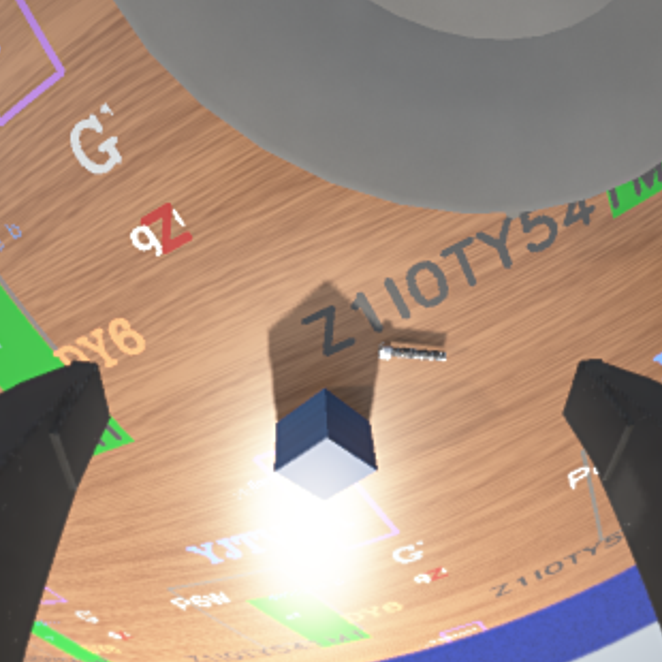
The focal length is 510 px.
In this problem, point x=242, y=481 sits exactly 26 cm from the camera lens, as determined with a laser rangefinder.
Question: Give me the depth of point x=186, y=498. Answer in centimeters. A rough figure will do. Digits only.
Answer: 27

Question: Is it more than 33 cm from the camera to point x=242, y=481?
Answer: No.

